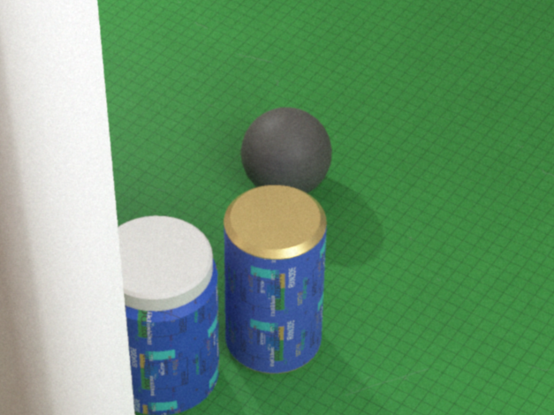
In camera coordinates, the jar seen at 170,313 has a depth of 117.9 centimeters.
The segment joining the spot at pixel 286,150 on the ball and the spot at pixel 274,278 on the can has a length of 16.8 centimeters.
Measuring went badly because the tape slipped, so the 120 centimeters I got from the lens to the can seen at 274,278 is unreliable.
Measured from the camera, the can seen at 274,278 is 120.5 centimeters away.
